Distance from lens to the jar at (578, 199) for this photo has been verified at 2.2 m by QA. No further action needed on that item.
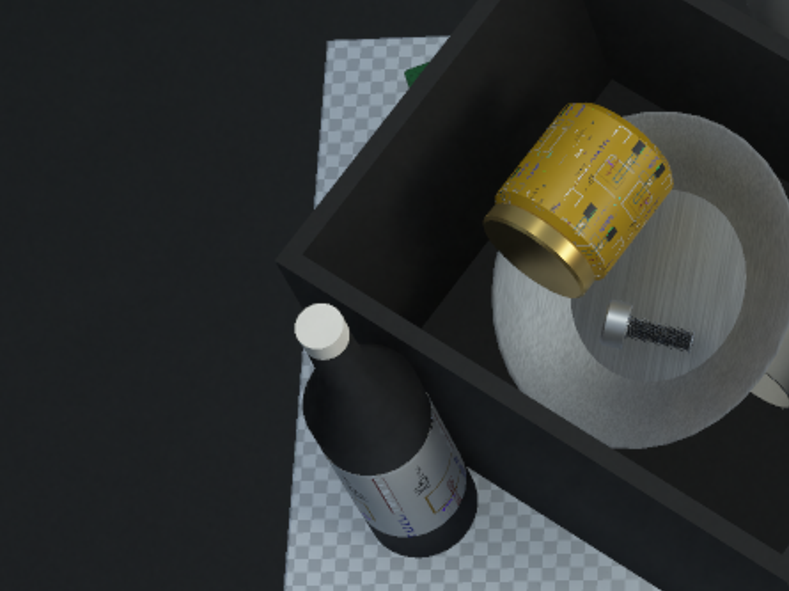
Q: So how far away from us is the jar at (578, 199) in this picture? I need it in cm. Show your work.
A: Distance from the camera = 220.0 cm (as stated)
There's nothing to calculate: the depth is 220.0 cm.
